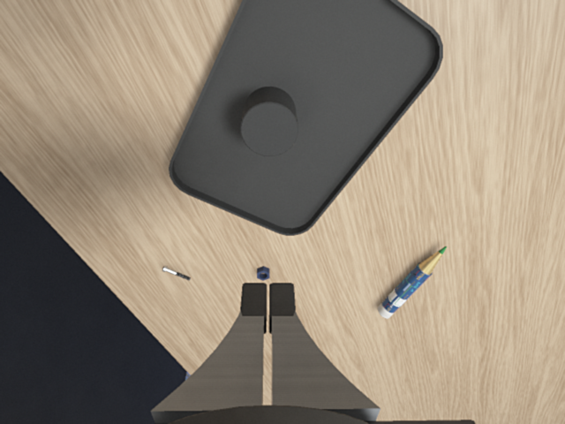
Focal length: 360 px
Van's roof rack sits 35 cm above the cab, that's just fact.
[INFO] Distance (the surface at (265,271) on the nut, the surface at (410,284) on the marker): 14.5 cm.
